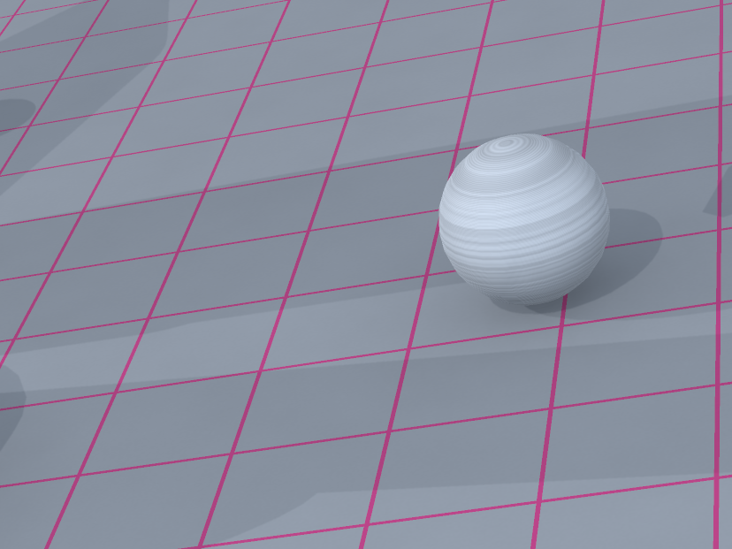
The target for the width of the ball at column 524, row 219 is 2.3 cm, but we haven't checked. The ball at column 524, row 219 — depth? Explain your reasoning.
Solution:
True size ≈ 3.9 cm
Opposite edges: (439, 219), (609, 219)
Size in pixels = 609 − 439 = 170 px
Focal length ≈ 2380 px
Distance = focal length × true size ÷ size in pixels = 2380 × 3.9 ÷ 170 = 54.6 cm
